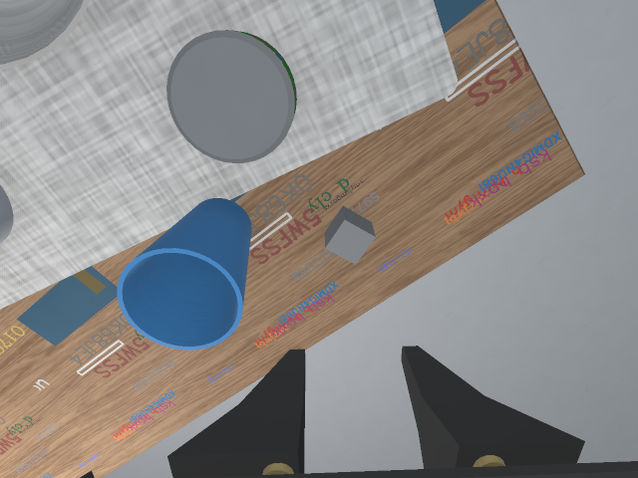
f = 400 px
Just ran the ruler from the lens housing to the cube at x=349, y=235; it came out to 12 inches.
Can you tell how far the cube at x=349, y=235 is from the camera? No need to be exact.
12 inches
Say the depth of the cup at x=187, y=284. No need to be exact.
approx. 12 inches
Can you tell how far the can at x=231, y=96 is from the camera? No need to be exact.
approx. 10 inches
